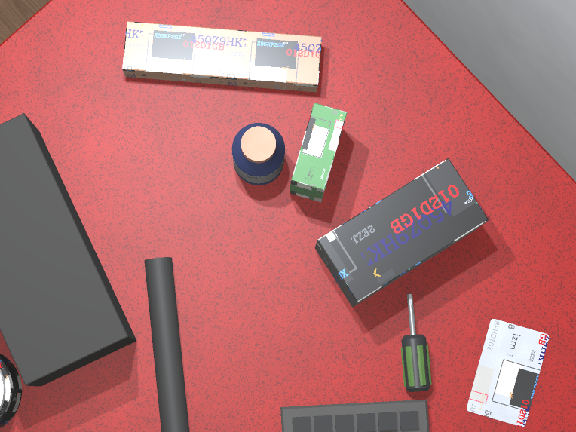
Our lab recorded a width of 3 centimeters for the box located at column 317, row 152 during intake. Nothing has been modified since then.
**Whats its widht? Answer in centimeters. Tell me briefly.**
3 centimeters

